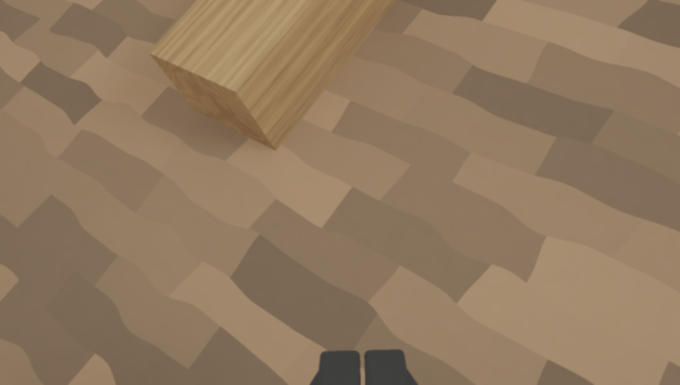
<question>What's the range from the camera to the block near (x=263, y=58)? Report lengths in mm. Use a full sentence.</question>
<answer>The depth at the block near (x=263, y=58) is 221 millimetres.</answer>
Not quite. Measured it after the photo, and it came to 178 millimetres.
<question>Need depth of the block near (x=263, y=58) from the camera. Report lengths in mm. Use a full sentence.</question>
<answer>Measured from the camera, the block near (x=263, y=58) is 178 millimetres away.</answer>
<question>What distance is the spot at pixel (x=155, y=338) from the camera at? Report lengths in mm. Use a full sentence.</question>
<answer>The camera sees the spot at pixel (x=155, y=338) at a depth of 176 millimetres.</answer>
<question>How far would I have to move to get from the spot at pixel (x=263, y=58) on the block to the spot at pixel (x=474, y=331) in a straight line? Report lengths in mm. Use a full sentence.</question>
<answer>In the real scene, the spot at pixel (x=263, y=58) on the block and the spot at pixel (x=474, y=331) are separated by 88 millimetres, point to point.</answer>
